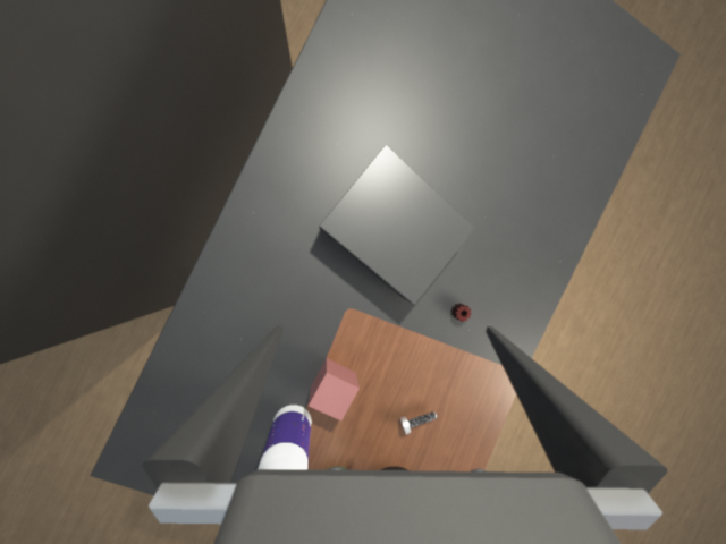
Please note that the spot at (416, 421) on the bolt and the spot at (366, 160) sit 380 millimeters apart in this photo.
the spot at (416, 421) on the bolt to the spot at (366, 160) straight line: 380 millimeters.
